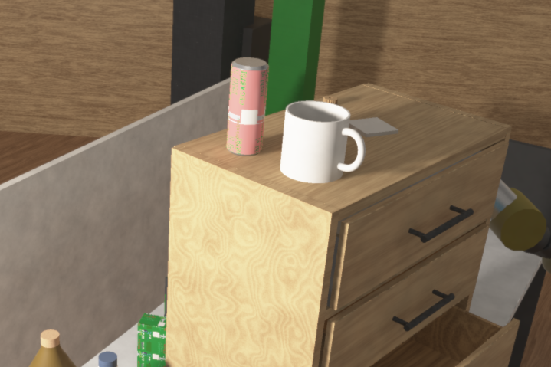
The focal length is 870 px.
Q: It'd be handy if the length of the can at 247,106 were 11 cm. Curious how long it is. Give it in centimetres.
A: About 14 cm
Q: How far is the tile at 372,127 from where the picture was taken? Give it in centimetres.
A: About 140 cm
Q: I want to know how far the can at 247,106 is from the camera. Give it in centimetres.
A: About 123 cm
